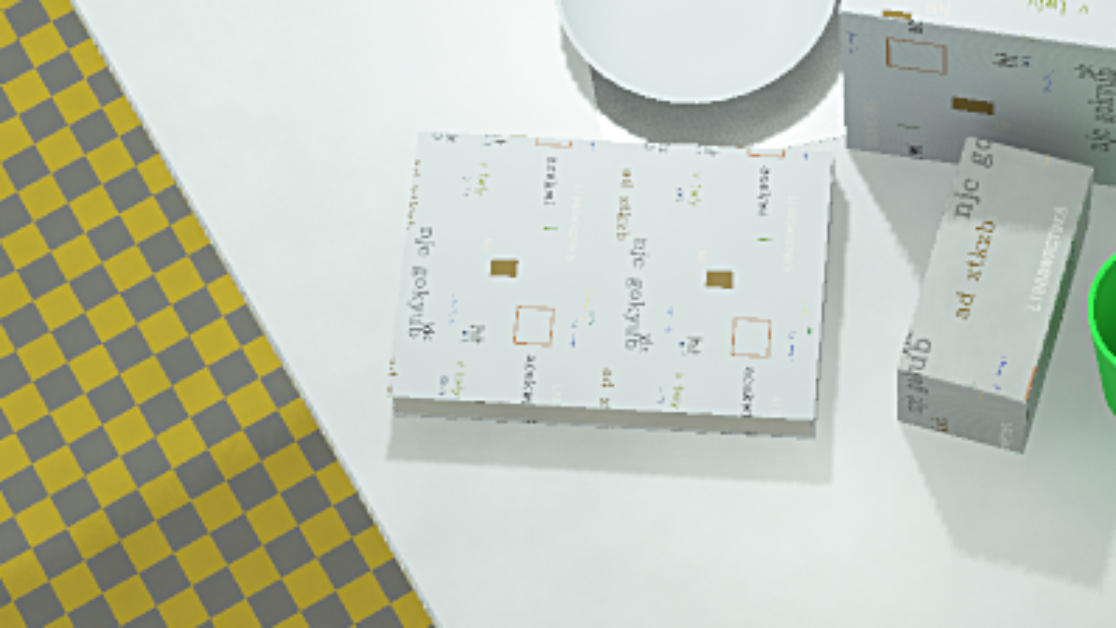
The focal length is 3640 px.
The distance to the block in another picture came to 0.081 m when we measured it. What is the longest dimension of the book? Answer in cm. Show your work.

Depth ≈ 196.6 cm
Edge pixels: (402, 272), (822, 295)
Size in pixels = √((822 - 402)² + (295 - 272)²) = 421 px
Actual size = depth × size in pixels / focal length = 196.6 × 421 / 3640 = 22.7 cm
